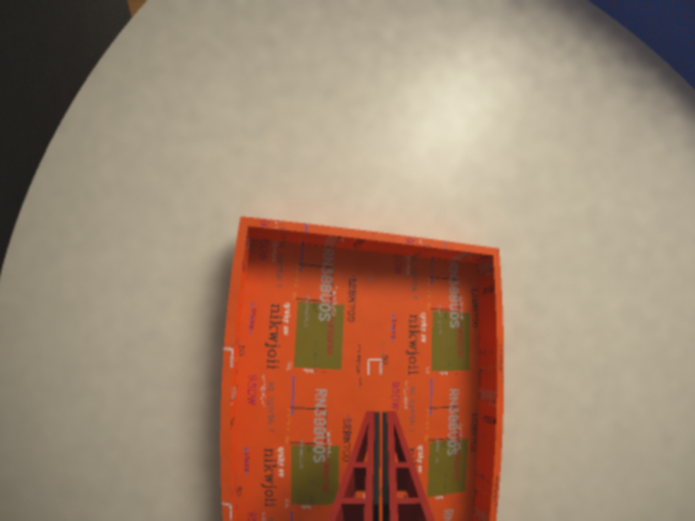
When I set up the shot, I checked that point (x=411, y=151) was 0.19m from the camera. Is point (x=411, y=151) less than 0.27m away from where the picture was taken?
Yes
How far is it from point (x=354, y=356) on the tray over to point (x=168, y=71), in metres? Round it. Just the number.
0.19
